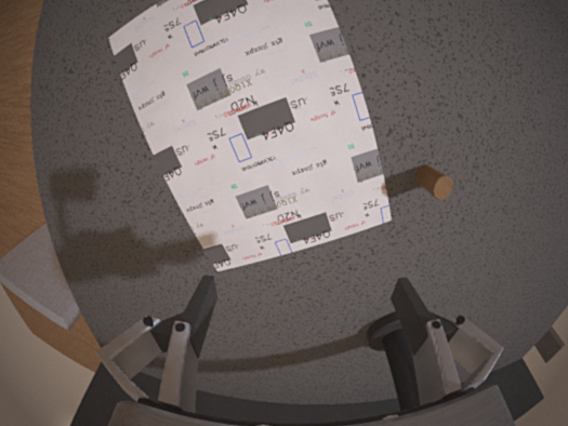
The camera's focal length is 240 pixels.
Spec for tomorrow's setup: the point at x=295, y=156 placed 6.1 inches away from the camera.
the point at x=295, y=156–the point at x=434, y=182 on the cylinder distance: 5.2 inches
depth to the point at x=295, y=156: 8.6 inches
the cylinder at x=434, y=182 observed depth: 7.5 inches
